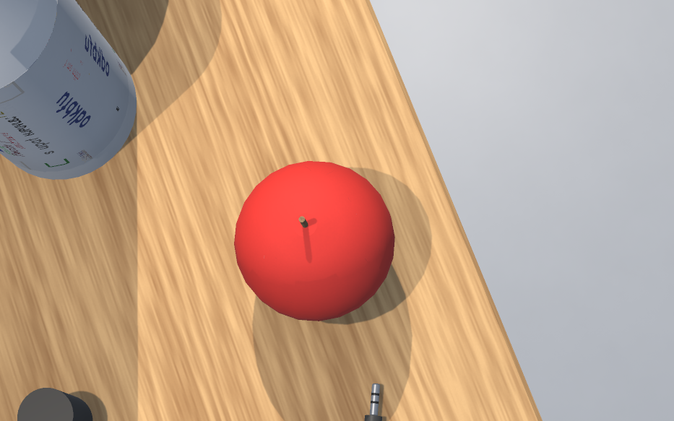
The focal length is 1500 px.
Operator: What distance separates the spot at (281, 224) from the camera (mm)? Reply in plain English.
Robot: The z-distance from the camera to the spot at (281, 224) is 612 mm.
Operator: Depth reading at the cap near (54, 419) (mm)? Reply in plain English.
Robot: The cap near (54, 419) has a depth from the camera of 636 mm.
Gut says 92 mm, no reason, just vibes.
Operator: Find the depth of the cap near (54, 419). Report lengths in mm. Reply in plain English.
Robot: The distance between the lens and the cap near (54, 419) is 636 mm.
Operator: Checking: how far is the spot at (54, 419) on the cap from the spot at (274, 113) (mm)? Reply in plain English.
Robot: Measured point to point, the spot at (54, 419) on the cap and the spot at (274, 113) are 169 mm apart.
